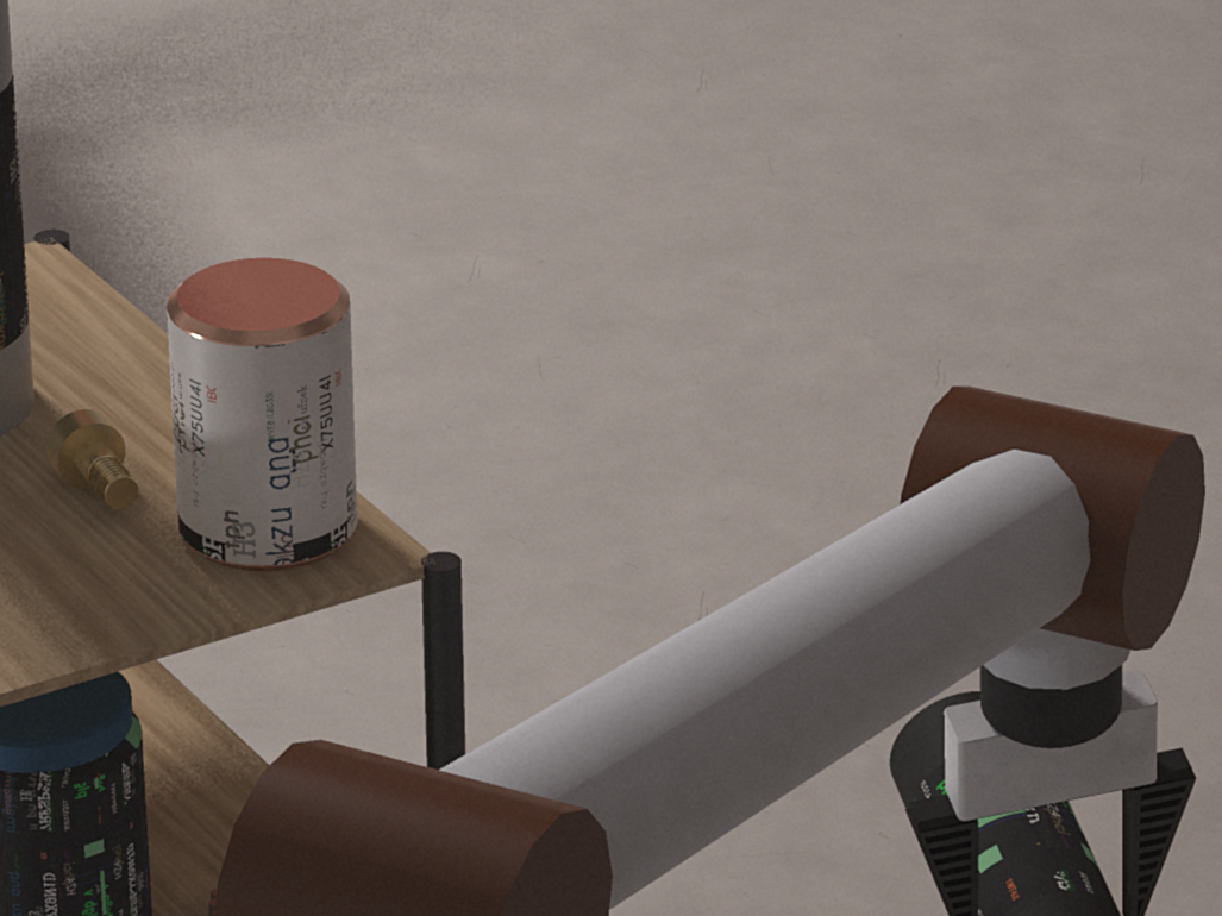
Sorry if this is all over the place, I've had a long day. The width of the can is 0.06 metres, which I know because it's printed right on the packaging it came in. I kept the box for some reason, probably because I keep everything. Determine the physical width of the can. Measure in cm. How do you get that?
True size ≈ 6.0 cm (your figure)
Answer: 6.0 cm
